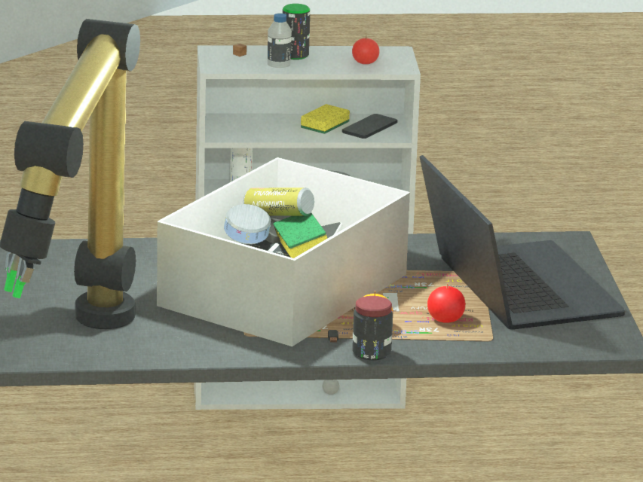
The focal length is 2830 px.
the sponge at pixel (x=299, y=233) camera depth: 5.25 meters
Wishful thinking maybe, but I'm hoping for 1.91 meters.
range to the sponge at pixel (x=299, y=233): 5.25 meters
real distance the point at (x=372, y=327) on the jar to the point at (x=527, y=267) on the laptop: 0.52 meters
